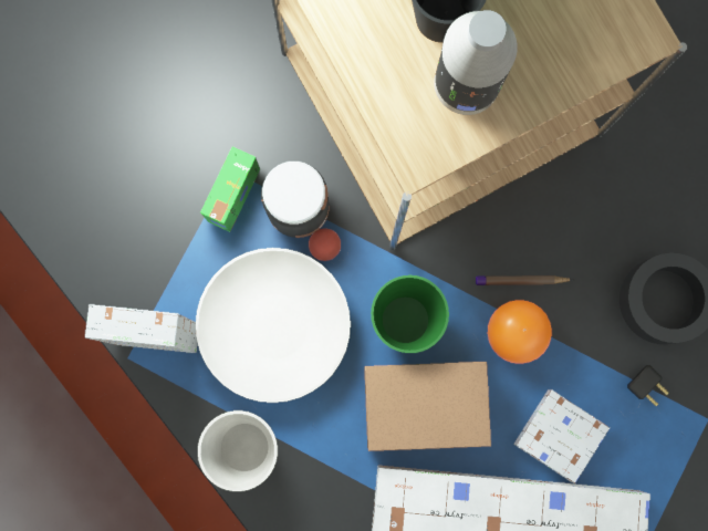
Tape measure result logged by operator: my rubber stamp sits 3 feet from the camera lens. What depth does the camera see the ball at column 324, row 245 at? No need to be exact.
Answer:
5 feet
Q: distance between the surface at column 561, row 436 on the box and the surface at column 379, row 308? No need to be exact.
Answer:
1 foot
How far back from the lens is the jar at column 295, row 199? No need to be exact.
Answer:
4 feet
